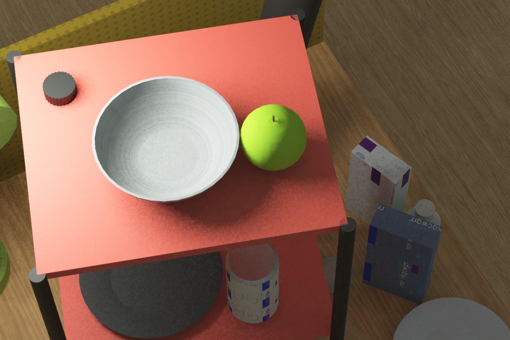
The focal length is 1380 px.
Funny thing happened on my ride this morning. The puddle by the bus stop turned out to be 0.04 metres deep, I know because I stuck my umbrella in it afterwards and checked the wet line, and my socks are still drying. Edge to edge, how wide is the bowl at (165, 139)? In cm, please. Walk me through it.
Distance from the camera ≈ 154.7 cm
Edges: (92, 145), (238, 132)
Size in pixels = √((238 − 92)² + (145 − 132)²) = 147 px
Actual size = distance from the camera × size in pixels ÷ focal length = 154.7 × 147 ÷ 1380 = 16.5 cm
